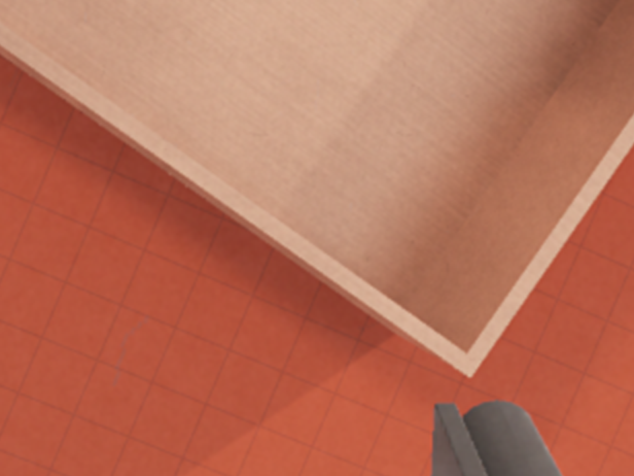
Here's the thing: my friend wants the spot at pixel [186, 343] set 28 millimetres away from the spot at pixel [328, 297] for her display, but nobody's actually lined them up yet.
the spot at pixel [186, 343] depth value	209 millimetres
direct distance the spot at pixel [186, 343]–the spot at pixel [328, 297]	25 millimetres
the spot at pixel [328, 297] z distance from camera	214 millimetres
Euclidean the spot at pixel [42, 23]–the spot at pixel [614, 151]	89 millimetres
